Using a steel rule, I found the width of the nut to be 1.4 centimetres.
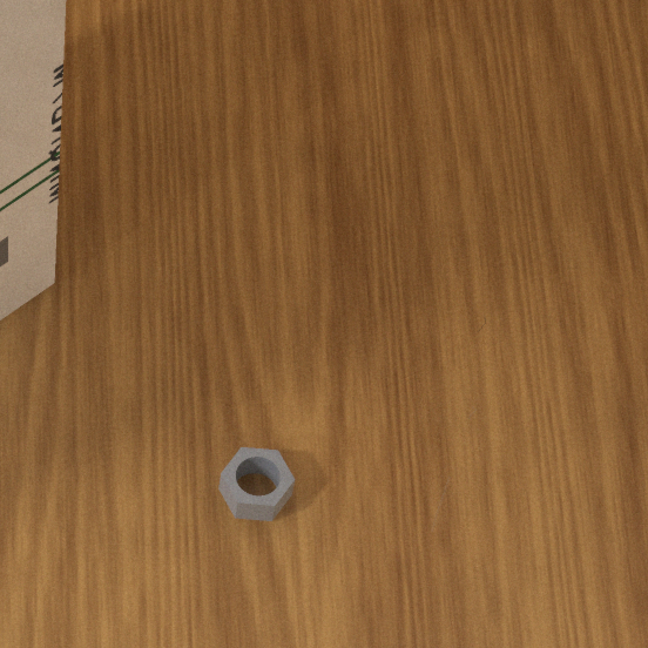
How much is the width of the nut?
1.4 centimetres
